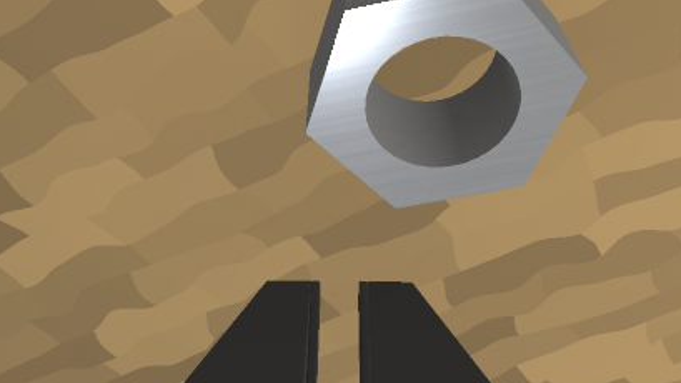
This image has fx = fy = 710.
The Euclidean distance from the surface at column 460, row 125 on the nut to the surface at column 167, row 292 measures 8.3 cm.
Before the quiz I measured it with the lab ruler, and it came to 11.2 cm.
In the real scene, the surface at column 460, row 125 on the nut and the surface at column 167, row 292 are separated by 11.2 cm, point to point.
